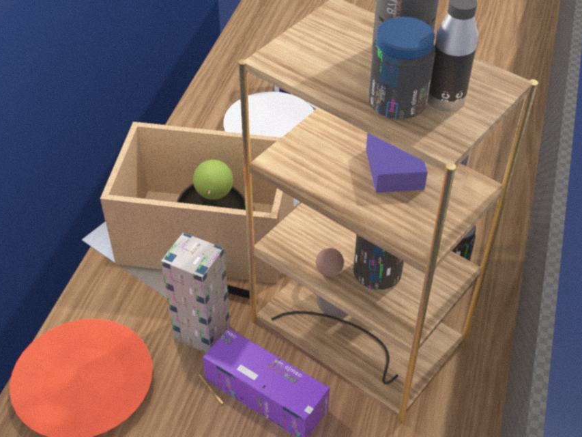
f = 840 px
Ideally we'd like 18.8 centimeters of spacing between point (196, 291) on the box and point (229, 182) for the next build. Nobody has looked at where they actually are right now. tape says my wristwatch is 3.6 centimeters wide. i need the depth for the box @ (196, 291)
128.1 centimeters

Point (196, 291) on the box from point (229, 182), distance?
28.1 centimeters

